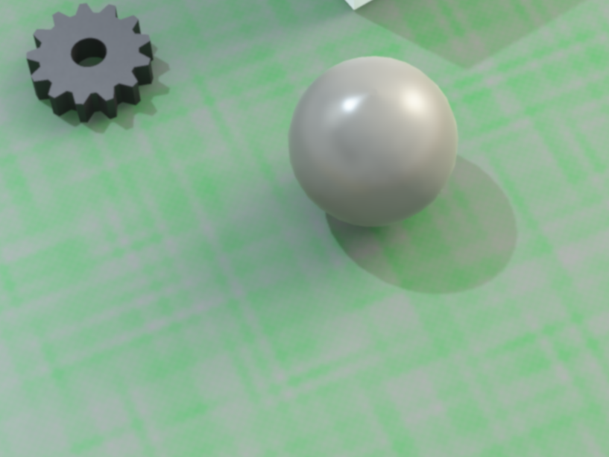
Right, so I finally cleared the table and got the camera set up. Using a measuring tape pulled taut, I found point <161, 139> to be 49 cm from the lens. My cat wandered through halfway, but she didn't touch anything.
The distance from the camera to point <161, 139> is 49 cm.
